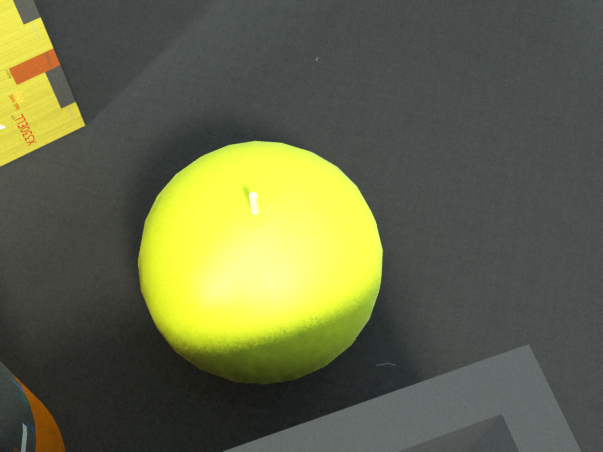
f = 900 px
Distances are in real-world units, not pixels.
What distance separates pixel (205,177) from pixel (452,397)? Around 11.8 cm.
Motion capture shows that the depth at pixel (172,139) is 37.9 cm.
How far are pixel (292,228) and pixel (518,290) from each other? Straight line: 11.5 cm.
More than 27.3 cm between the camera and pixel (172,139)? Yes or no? Yes.
